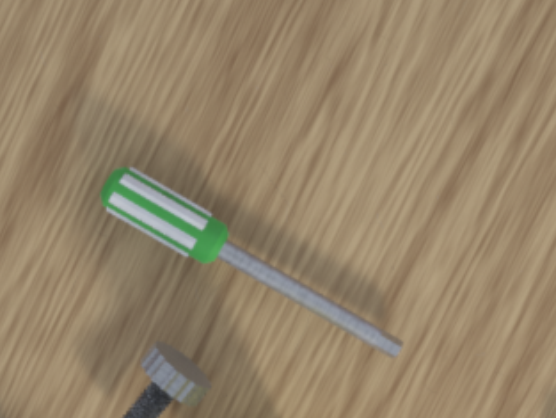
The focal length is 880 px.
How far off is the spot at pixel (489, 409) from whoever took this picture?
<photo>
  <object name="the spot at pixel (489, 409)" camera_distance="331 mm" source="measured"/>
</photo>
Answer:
331 mm.
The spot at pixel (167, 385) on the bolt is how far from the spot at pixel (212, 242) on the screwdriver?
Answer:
52 mm.
